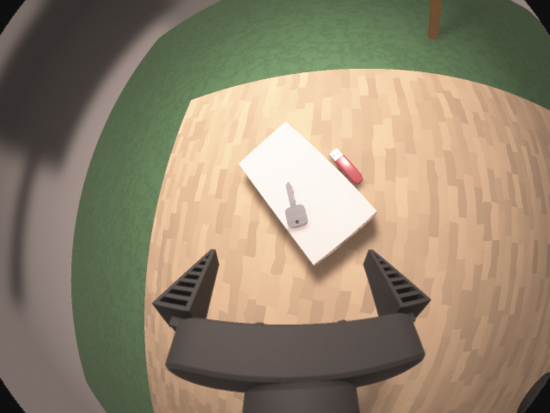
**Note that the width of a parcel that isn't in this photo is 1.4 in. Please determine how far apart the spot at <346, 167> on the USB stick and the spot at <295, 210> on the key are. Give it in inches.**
3 in

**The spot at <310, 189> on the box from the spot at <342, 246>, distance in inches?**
2.7 in

